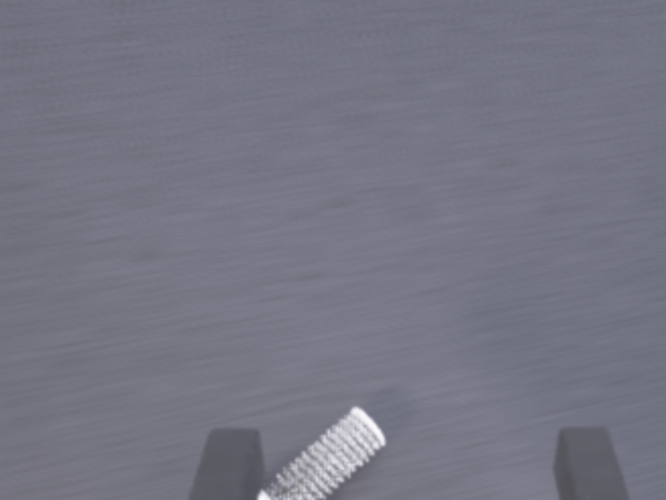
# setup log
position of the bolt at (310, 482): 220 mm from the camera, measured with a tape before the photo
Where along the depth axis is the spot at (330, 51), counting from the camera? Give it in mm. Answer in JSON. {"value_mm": 317}
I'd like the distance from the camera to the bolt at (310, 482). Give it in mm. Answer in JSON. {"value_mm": 220}
